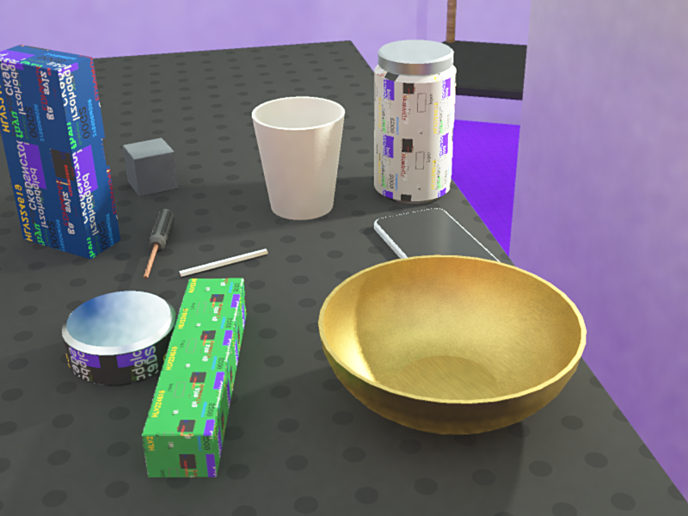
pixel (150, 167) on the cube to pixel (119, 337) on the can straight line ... 32 cm
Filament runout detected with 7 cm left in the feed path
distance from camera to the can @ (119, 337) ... 67 cm
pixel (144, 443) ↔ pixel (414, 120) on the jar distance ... 44 cm
